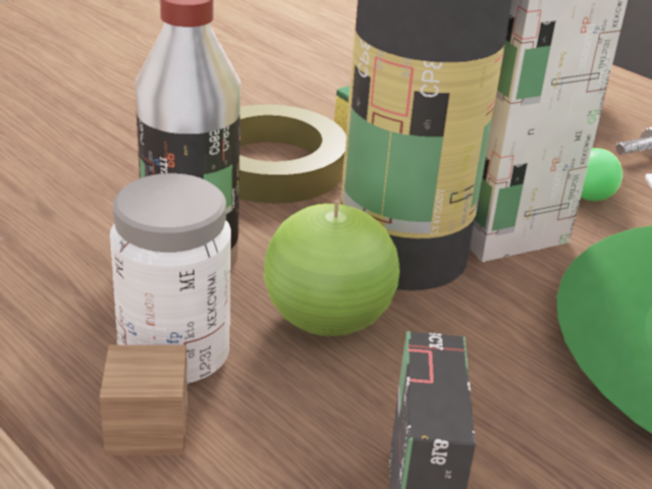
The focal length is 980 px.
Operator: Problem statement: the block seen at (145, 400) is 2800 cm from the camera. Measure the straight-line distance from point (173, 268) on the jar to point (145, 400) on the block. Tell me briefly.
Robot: Around 6.6 cm, point to point.
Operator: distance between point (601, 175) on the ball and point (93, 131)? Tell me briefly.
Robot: Around 39.1 cm.
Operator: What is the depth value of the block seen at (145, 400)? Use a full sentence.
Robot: About 47.1 cm, going by the photo. Is 2800 cm a typo?
